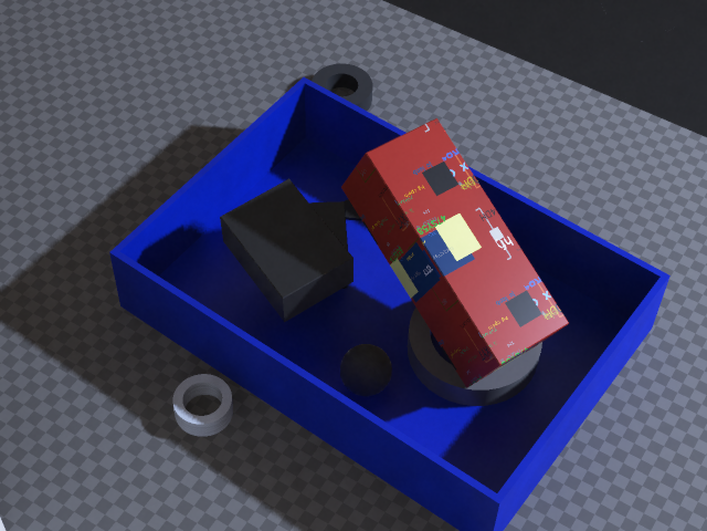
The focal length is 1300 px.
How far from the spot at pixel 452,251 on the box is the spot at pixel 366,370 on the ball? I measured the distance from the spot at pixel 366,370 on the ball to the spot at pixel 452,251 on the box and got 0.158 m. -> It's 0.158 m.
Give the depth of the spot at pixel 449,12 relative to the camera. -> 3.531 m.
